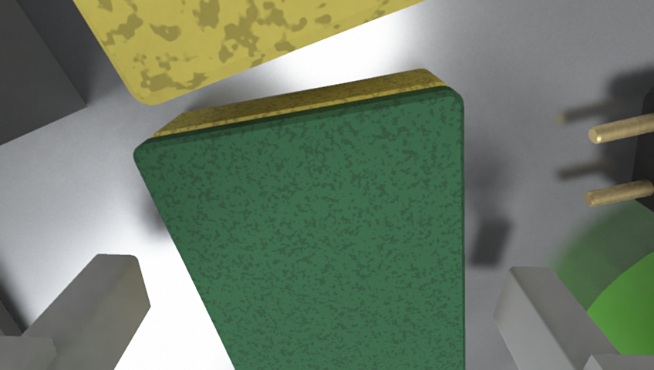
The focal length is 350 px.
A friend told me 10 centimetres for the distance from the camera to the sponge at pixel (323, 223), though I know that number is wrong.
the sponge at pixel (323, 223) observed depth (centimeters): 8
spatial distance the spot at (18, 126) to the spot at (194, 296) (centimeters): 8
